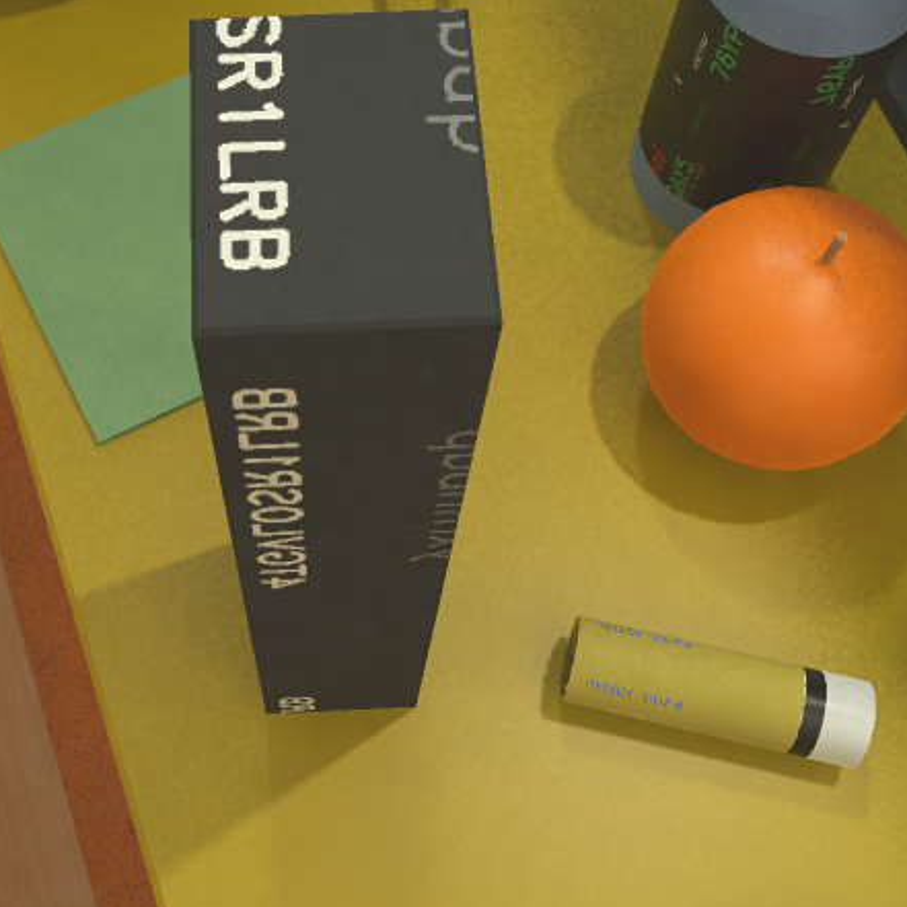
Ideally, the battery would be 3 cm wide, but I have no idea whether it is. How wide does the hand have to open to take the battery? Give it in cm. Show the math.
Depth ~ 32.4 cm
Edge pixels: (709, 733), (728, 651)
Span in pixels = sqrt((728 - 709)**2 + (733 - 651)**2) = 84 px
Focal length ~ 1380 px
Physical span = depth * span in pixels / focal length = 32.4 * 84 / 1380 = 2.0 cm
